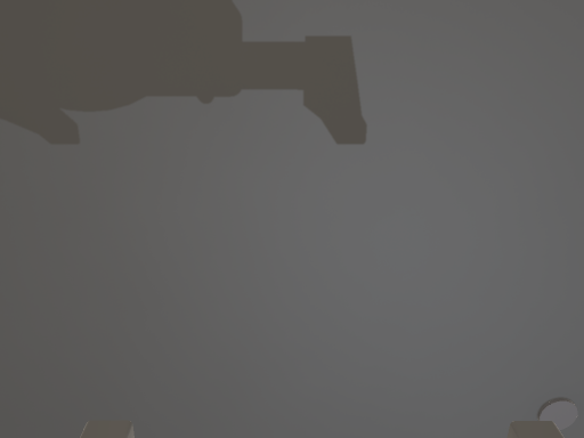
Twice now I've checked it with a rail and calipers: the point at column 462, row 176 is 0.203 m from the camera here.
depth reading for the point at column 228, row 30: 0.179 m
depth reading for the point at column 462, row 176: 0.203 m
